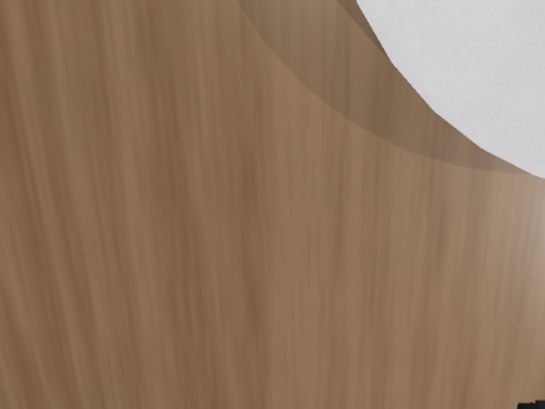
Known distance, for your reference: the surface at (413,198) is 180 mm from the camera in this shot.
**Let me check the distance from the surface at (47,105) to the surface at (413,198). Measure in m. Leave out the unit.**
0.092

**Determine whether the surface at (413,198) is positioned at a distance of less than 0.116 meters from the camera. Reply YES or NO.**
NO

